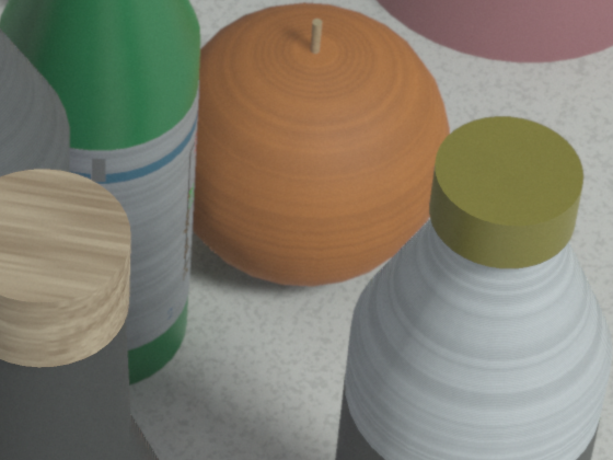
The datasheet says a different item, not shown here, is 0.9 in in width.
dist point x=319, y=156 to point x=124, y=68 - 3.1 in
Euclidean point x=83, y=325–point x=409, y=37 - 15 in
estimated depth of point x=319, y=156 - 29.1 in
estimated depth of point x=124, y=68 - 26.7 in
